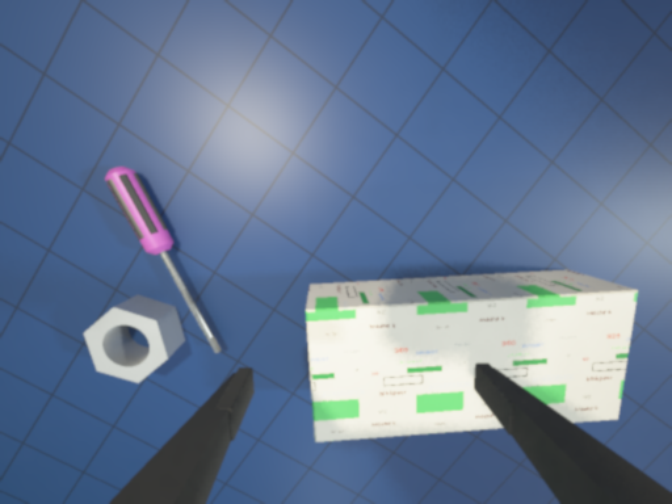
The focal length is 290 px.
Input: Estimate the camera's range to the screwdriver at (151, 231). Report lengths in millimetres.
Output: About 149 mm.
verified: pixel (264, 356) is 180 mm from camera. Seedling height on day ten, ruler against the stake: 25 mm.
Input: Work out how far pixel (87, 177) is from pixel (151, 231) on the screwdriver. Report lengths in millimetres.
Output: About 50 mm.
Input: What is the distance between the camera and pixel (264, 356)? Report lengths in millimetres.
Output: 180 mm.
